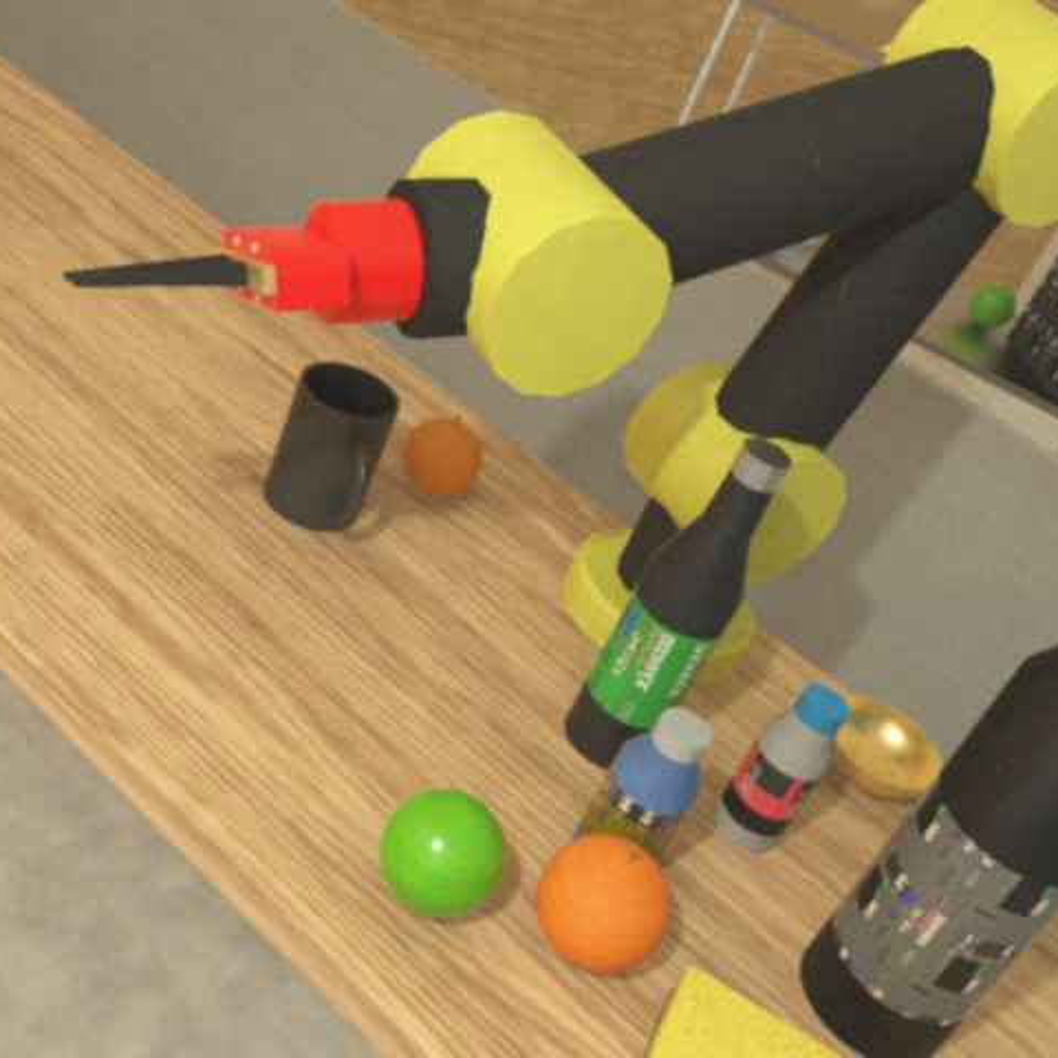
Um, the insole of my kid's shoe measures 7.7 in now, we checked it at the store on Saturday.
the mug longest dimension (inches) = 4.6
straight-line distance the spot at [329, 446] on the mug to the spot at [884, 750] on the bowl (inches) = 17.6
